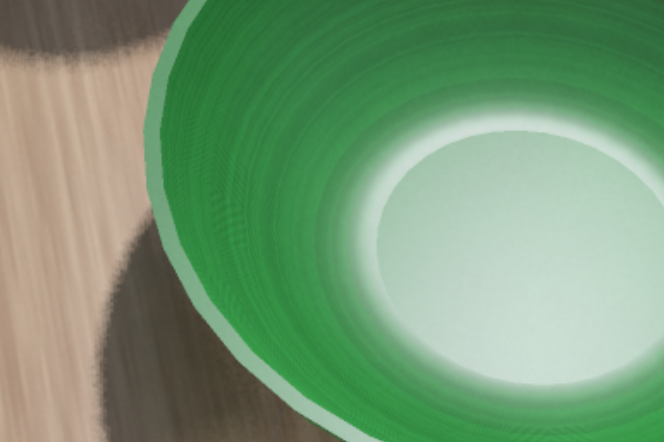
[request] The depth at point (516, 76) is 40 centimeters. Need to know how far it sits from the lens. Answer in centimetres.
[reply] 40 centimeters
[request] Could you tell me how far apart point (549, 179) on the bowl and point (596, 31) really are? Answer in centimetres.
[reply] 3.6 centimeters
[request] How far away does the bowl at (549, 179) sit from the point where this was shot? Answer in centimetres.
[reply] 38.7 centimeters
